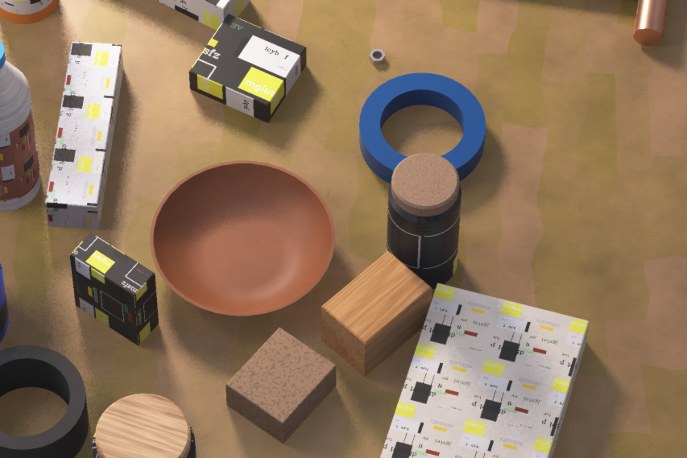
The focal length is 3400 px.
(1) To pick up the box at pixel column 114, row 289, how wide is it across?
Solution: Roughly 0.09 m.
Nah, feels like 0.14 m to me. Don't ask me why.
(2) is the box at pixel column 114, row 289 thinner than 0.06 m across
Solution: No.
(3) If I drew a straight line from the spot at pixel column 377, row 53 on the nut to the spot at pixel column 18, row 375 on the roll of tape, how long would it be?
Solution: Roughly 0.47 m.
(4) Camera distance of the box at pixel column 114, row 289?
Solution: Roughly 2.89 m.
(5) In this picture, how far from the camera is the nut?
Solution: Roughly 3.11 m.
